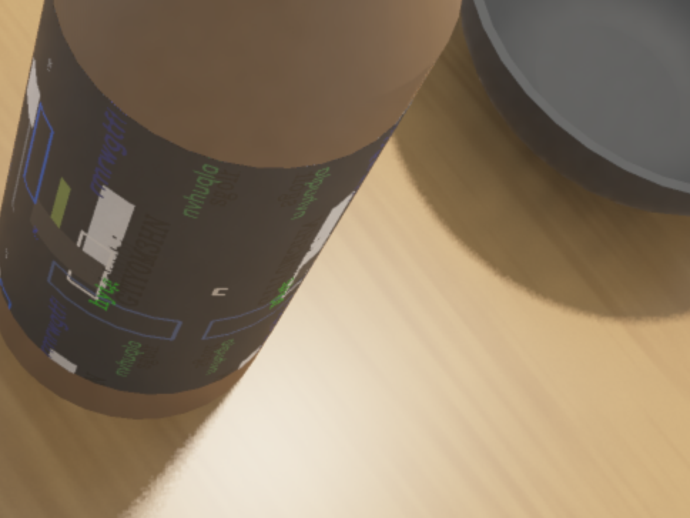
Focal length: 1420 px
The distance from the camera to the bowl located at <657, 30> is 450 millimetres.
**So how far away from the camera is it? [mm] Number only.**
450

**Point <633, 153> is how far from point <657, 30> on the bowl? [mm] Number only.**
51

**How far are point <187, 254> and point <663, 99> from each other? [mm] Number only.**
216

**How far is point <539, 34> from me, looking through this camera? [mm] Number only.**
433

